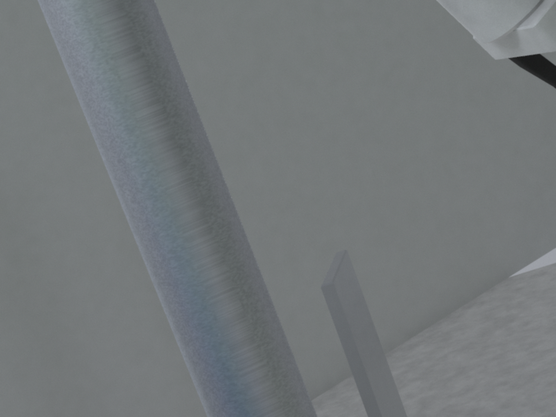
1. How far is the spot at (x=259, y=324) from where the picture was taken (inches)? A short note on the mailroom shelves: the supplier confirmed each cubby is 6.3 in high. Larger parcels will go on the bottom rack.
19.1 in.
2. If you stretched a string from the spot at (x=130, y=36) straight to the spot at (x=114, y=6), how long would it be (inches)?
0.5 in.
